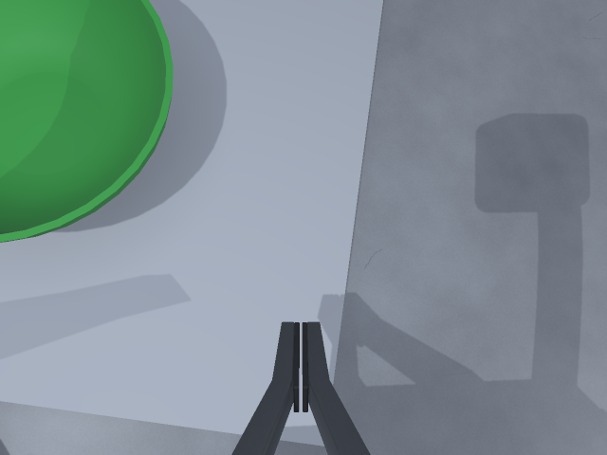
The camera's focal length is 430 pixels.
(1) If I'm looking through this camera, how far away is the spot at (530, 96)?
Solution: 0.261 meters from the camera.
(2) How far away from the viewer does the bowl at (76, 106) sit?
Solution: Close to 0.22 meters.
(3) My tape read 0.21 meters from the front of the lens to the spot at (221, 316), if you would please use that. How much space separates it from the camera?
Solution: Depth: 0.21 meters.
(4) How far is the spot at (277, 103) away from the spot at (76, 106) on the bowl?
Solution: 0.105 meters
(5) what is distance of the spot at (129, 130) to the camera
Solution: 0.216 meters from the camera.
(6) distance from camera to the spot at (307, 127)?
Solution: That's 0.238 meters.
